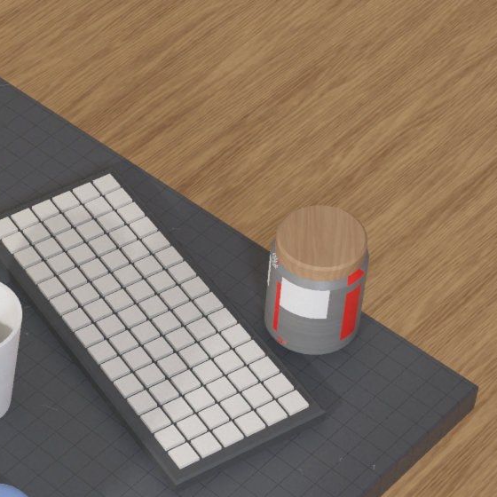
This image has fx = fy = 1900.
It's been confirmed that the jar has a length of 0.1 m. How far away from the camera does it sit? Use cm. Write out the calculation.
Real size ≈ 10.0 cm (from the question)
Edge pixels: (307, 353), (326, 206)
Size in the image = √((326 − 307)² + (353 − 206)²) = 148 px
Depth = focal length × real size ÷ size in the image = 1900 × 10.0 ÷ 148 = 128.4 cm
